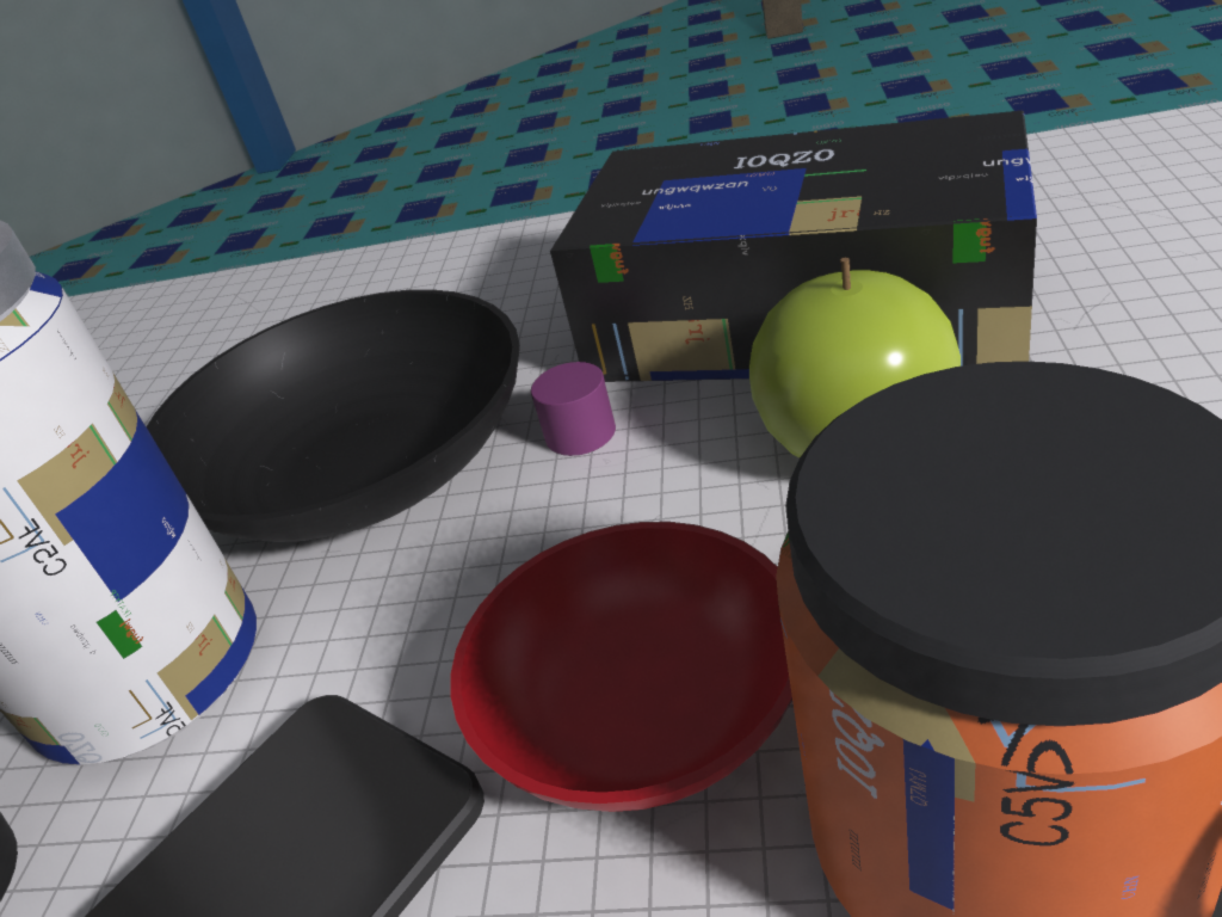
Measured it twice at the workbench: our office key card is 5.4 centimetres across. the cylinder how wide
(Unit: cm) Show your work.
Depth ≈ 37.8 cm
Endpoints: (538, 417), (609, 400)
Span in the image = √((609 − 538)² + (417 − 400)²) = 73 px
Focal length ≈ 1000 px
Actual span = depth × span in the image ÷ focal length = 37.8 × 73 ÷ 1000 = 2.8 cm
